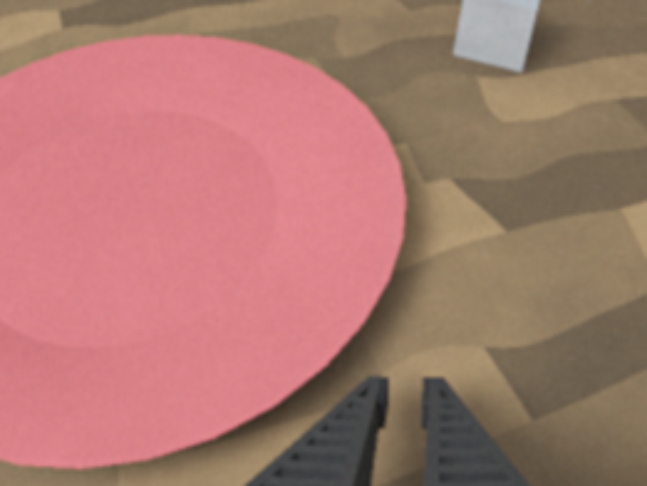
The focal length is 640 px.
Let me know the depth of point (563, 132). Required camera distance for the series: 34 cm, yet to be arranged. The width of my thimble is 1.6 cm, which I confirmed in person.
That's 29 cm.

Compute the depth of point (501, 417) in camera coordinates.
Point (501, 417) sits about 19.1 cm away.

